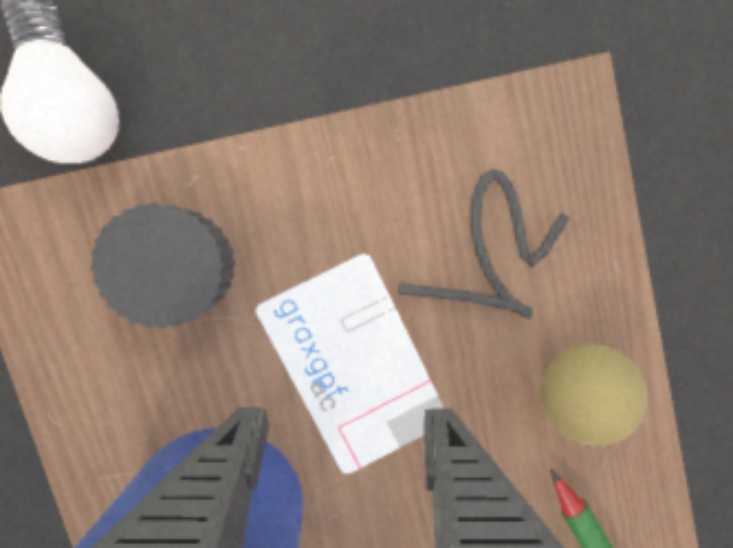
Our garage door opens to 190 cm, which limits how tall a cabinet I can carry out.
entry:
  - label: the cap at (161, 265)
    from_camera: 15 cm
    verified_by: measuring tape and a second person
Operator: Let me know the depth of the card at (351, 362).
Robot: ~17.3 cm
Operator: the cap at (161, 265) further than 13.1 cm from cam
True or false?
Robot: true
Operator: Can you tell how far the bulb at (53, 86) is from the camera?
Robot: ~13.9 cm
